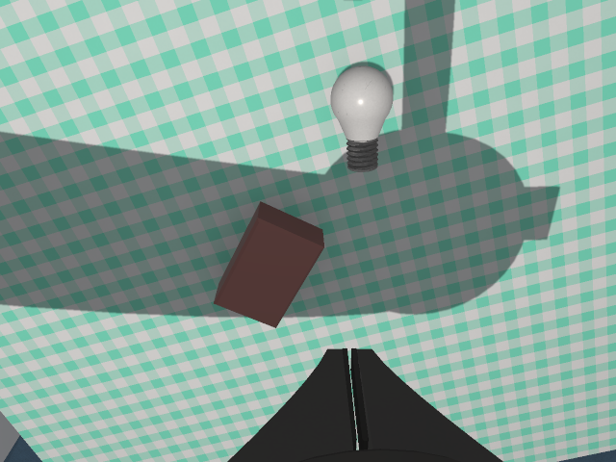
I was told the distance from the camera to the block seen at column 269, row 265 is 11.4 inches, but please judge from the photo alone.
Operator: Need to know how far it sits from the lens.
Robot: 8.8 inches
